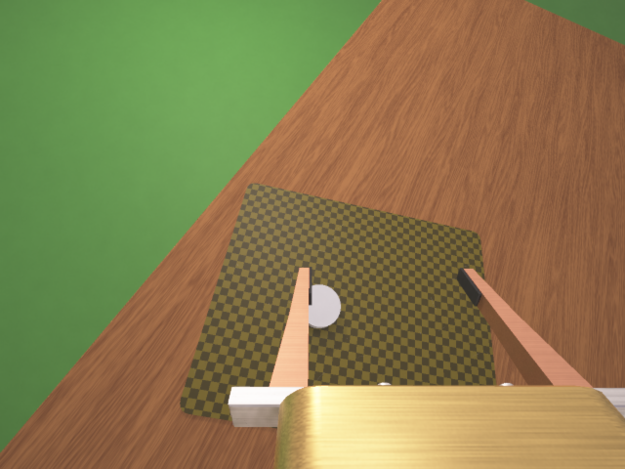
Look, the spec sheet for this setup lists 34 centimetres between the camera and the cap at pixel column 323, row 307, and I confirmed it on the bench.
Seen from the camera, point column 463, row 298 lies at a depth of 39 centimetres.
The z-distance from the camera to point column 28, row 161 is 98 centimetres.
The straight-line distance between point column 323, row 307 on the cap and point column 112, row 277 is 80 centimetres.
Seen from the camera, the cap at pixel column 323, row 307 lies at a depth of 34 centimetres.
